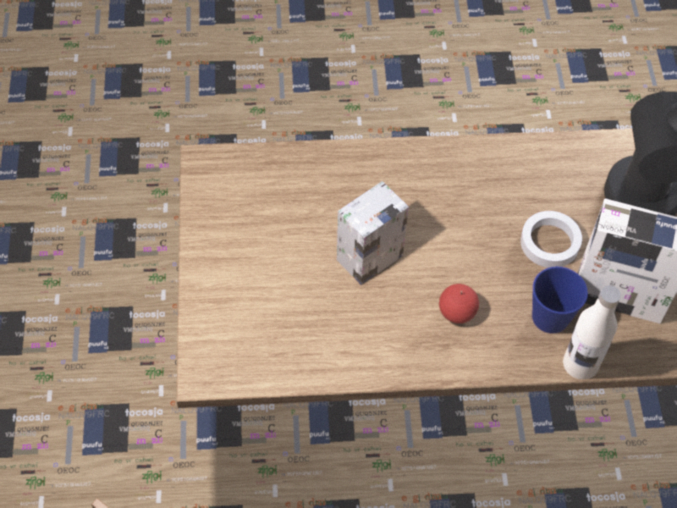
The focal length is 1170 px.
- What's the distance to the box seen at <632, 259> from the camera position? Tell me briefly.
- Approximately 1.87m.
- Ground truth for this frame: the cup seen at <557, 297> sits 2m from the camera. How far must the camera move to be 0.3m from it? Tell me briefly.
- That comes to 1.7m.
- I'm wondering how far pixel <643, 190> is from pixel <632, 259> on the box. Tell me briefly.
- I get 0.24m.
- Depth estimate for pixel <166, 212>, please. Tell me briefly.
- 2.91m.
